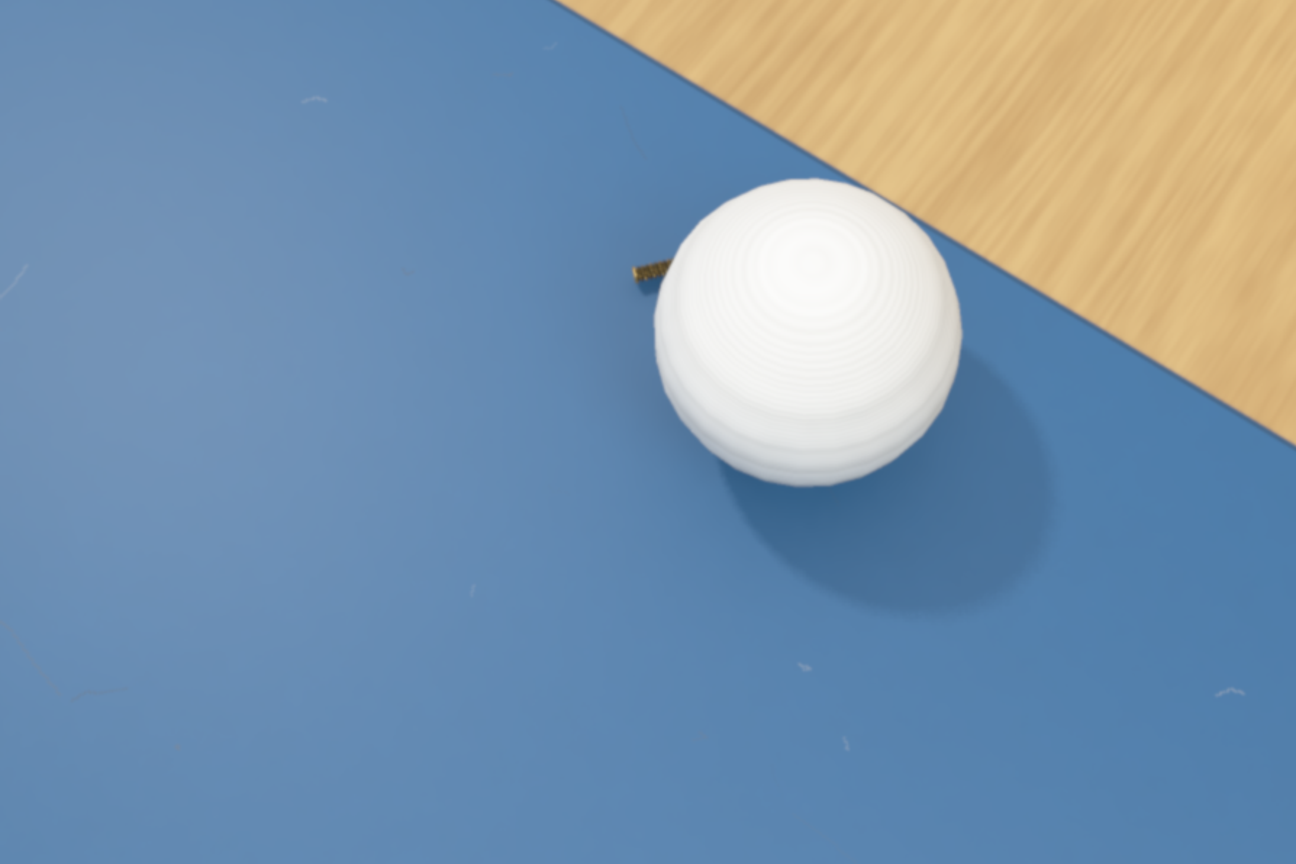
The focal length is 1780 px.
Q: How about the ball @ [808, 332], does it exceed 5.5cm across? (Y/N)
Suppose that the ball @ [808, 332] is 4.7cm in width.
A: N
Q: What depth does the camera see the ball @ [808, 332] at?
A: Around 25.8cm
